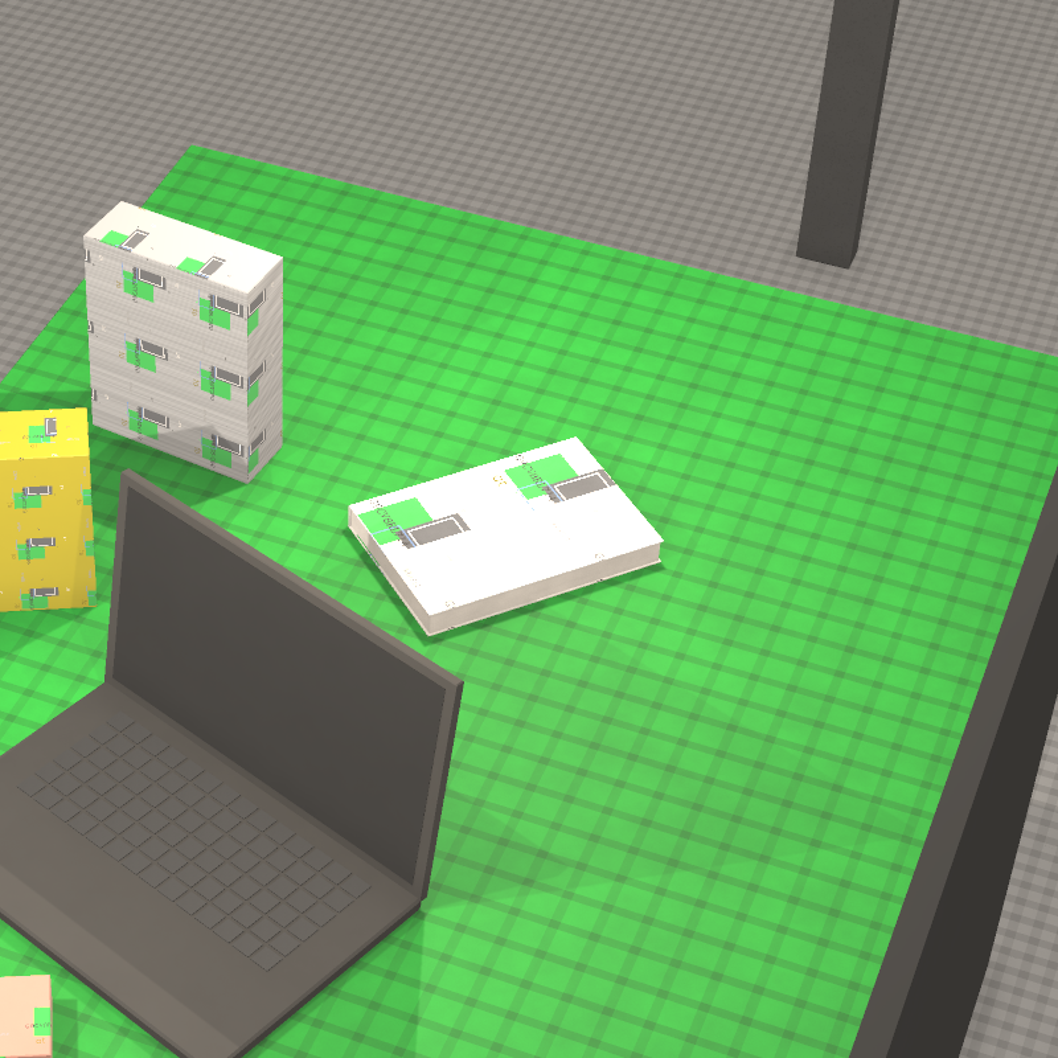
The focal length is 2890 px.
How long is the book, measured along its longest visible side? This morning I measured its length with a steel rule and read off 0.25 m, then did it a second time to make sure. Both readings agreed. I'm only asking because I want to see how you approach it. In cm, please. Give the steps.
True span = 25.0 cm (as stated)
Answer: 25.0 cm
